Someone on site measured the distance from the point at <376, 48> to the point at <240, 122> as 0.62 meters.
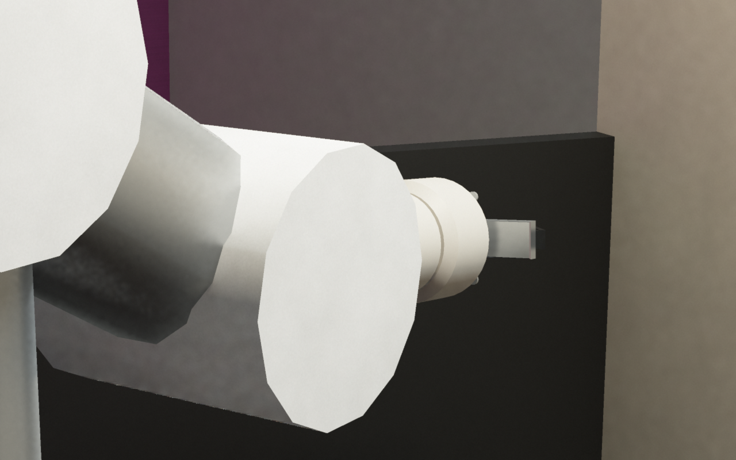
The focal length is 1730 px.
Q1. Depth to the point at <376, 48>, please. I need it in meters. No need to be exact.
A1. 4.69 meters

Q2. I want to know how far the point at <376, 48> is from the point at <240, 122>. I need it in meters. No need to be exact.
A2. 0.62 meters

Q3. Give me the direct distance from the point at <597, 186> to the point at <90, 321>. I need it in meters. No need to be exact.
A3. 0.53 meters

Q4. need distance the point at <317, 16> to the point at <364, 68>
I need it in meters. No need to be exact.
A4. 0.23 meters

